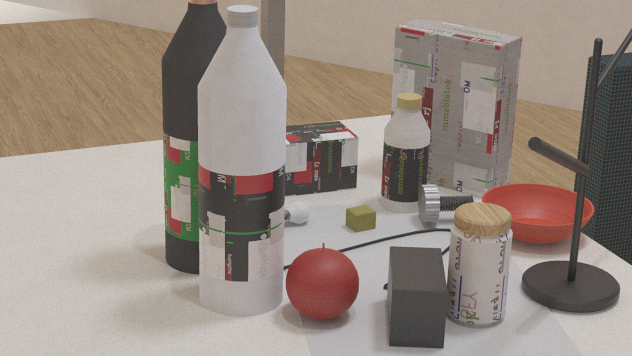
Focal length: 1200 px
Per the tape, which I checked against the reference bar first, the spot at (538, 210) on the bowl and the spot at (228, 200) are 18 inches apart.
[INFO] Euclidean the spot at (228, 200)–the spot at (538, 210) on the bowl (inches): 18
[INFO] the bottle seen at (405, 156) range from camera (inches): 56.3
